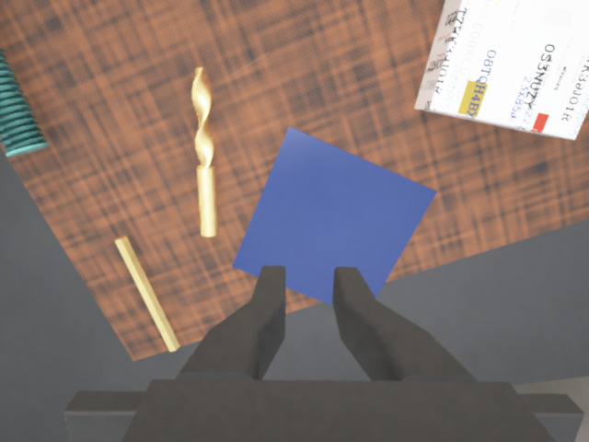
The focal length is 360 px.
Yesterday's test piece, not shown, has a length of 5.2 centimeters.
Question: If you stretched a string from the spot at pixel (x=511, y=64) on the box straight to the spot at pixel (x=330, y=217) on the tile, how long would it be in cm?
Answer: Straight line: 11 centimeters.

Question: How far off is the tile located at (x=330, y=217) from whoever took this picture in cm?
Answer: Close to 20.3 centimeters.

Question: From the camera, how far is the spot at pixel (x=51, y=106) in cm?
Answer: I'd say 18.9 centimeters.

